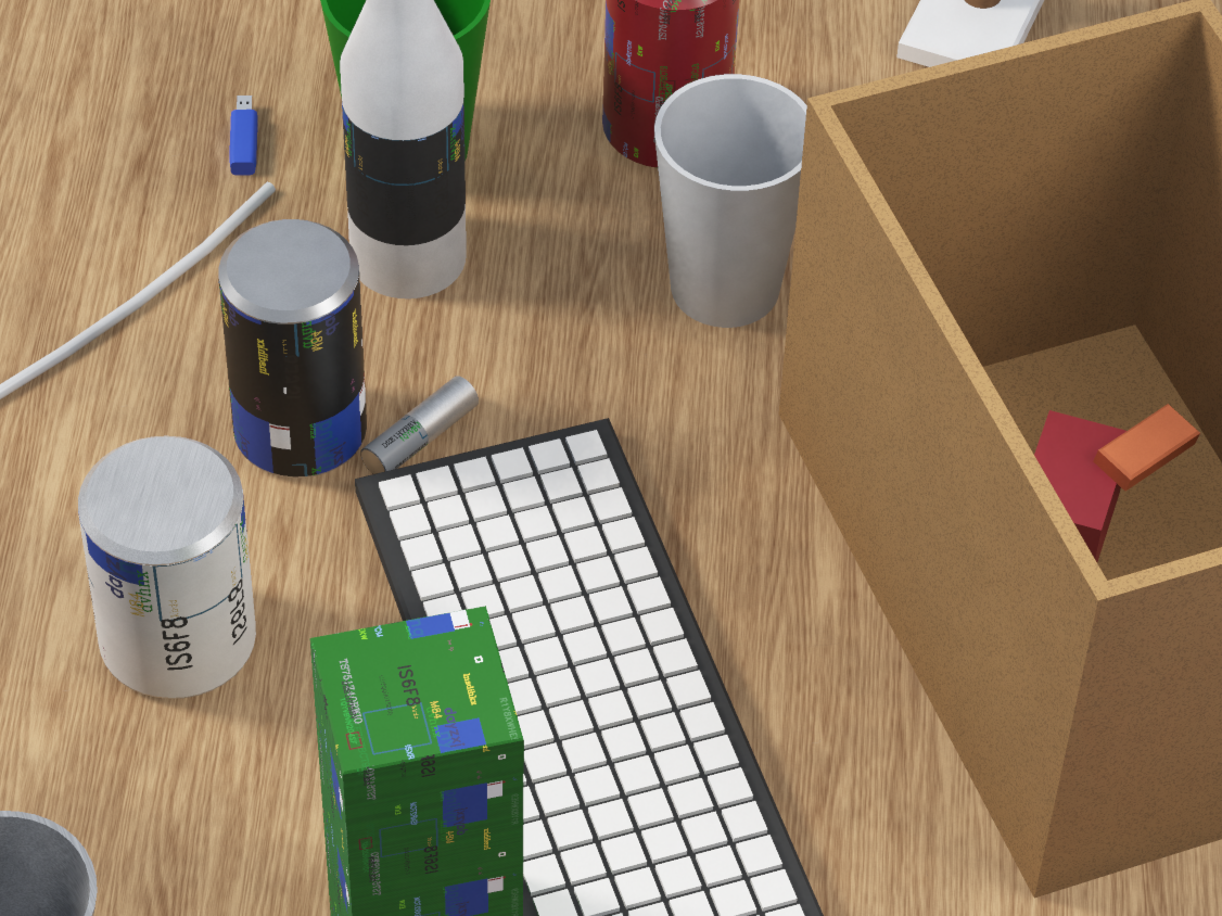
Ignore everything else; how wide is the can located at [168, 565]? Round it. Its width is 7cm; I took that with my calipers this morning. 7cm
